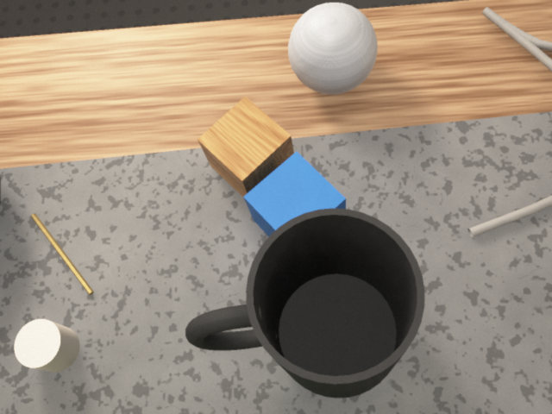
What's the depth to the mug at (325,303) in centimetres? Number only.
34.1
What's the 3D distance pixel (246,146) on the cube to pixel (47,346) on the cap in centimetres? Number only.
15.9
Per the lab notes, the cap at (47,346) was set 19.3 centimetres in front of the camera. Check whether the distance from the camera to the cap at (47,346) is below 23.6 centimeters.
Yes
